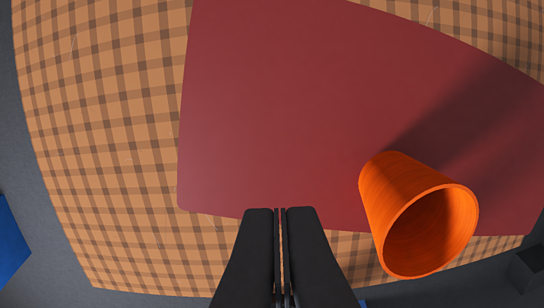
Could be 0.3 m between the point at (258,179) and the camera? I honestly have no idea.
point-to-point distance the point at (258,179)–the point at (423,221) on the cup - 0.168 m
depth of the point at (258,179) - 0.273 m
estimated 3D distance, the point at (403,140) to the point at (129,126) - 0.273 m
